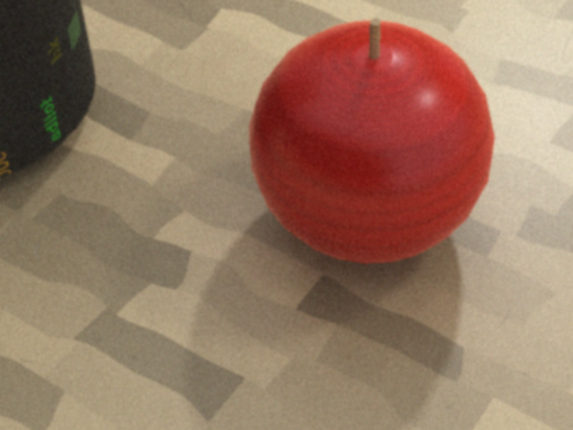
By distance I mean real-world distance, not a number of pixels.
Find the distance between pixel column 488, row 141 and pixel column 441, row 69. ~2.1 cm
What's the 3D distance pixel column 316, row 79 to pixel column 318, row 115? ~1 cm
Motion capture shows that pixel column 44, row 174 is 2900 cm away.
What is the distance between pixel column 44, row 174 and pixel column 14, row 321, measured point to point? ~4.9 cm
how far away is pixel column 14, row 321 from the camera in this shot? ~28.9 cm
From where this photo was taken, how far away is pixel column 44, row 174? I think there's been a mix-up: it looks like 32.1 cm, not 2900 cm.
